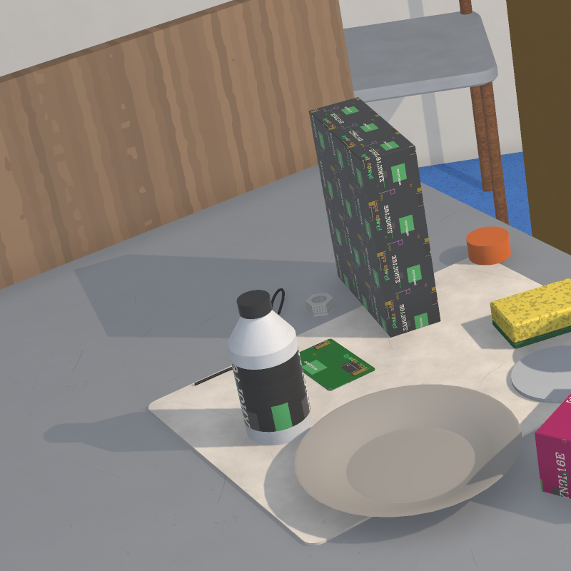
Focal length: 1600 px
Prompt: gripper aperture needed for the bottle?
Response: 0.06 metres.

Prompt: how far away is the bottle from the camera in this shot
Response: 1.43 metres.

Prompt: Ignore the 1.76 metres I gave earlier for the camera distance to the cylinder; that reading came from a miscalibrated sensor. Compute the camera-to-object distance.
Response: 1.71 metres.

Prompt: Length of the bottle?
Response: 0.15 metres.

